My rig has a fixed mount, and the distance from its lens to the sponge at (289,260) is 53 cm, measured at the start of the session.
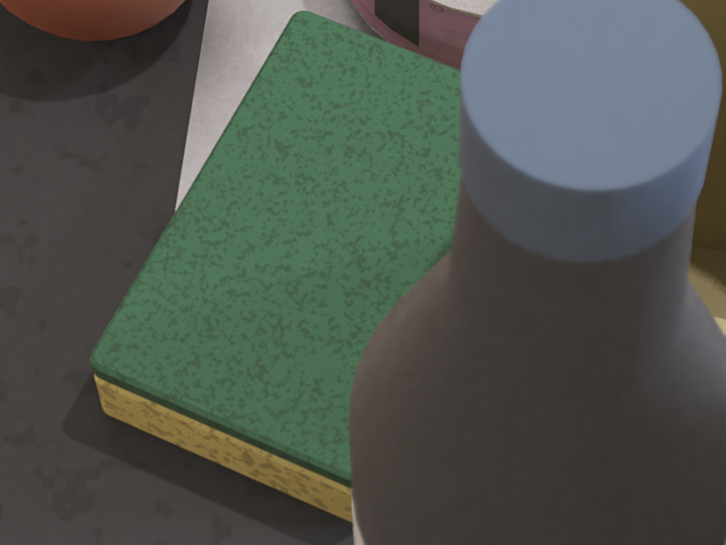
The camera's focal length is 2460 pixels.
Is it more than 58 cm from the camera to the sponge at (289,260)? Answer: nope
